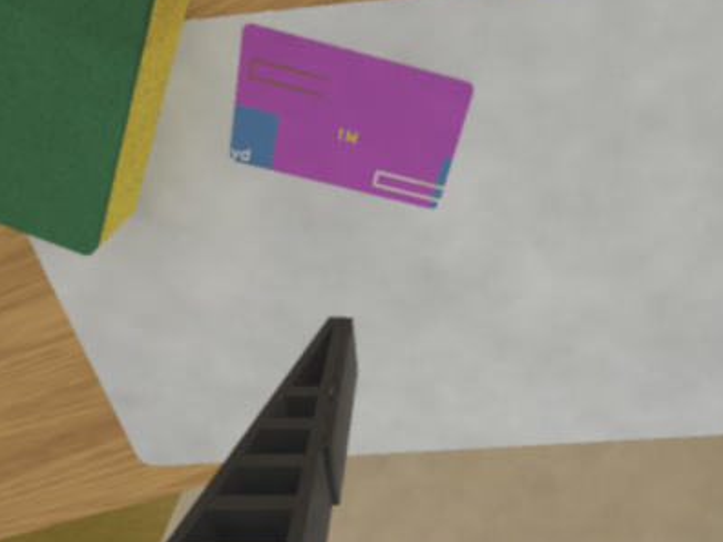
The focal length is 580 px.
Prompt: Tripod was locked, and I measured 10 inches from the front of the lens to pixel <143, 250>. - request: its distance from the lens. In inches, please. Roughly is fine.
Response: 10 inches

